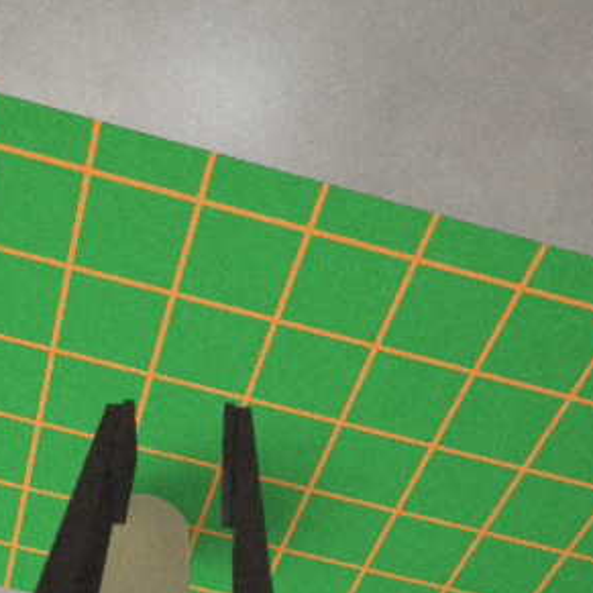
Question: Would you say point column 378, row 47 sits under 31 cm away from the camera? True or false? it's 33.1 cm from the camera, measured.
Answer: False

